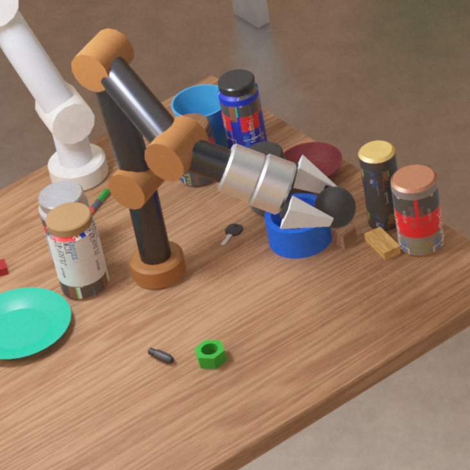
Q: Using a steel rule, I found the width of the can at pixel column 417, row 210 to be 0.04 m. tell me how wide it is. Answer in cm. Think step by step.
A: Physical size: about 4.0 cm, as given
No estimate is needed, so the answer is 4.0 cm.
